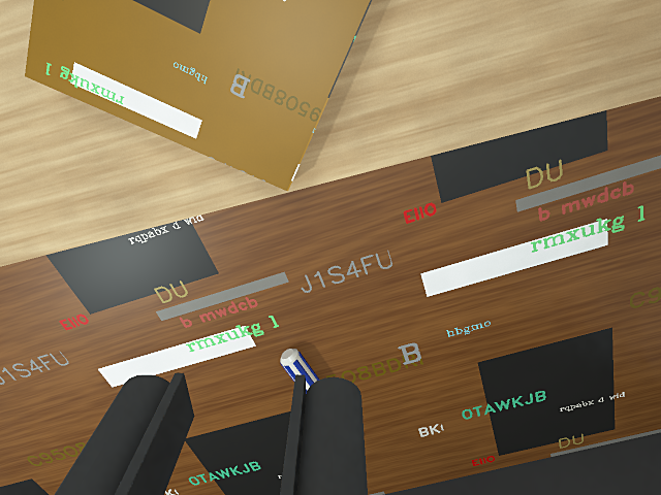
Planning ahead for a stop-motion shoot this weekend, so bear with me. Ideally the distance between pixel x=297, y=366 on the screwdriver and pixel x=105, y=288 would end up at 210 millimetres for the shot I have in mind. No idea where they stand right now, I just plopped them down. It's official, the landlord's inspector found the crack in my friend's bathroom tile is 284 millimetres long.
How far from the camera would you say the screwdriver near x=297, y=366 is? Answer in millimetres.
334 millimetres

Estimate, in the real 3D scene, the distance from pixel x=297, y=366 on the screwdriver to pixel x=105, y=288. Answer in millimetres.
171 millimetres

